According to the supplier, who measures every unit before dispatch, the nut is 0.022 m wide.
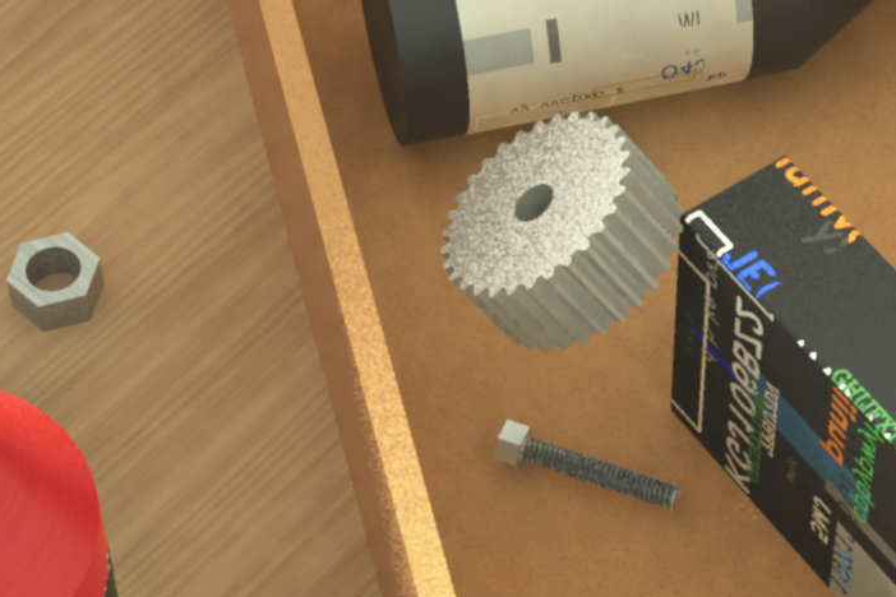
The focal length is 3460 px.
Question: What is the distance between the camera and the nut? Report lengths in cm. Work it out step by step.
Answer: Actual size = 2.2 cm (given)
Edge pixels: (9, 293), (100, 271)
Size in the image = √((100 − 9)² + (293 − 271)²) = 94 px
Distance = focal length × actual size / size in the image = 3460 × 2.2 / 94 = 81.0 cm
